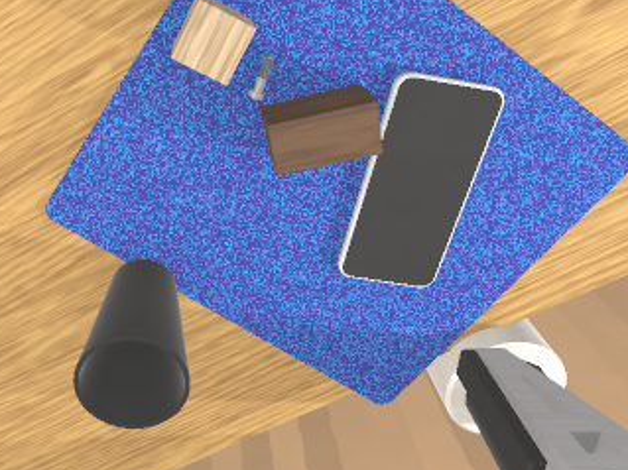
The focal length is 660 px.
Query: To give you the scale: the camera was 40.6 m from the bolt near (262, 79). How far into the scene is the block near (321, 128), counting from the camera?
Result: 39.1 centimetres
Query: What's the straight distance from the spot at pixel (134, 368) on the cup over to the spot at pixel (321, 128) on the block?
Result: 19.6 centimetres
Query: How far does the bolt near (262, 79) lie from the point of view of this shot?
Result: About 40.6 centimetres, going by the photo. Is 40.6 m a typo?
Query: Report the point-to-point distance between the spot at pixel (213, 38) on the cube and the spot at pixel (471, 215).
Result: 22.2 centimetres
